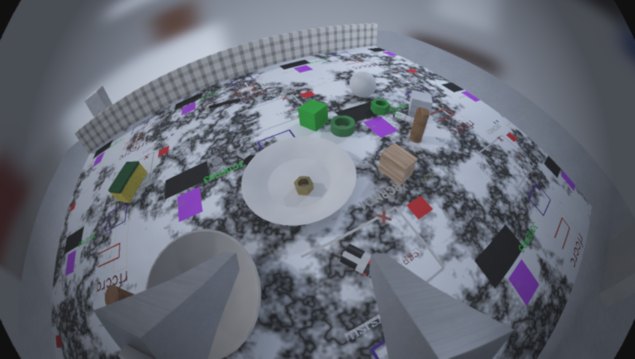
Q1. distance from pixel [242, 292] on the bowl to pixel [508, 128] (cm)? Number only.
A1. 70.3

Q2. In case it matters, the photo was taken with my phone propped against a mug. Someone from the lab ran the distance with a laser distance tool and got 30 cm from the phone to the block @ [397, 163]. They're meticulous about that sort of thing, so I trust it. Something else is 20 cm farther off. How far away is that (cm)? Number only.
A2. 50

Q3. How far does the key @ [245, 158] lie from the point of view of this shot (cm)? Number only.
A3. 38.1

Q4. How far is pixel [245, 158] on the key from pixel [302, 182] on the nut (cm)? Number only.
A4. 13.1

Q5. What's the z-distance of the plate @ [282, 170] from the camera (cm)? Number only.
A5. 35.2

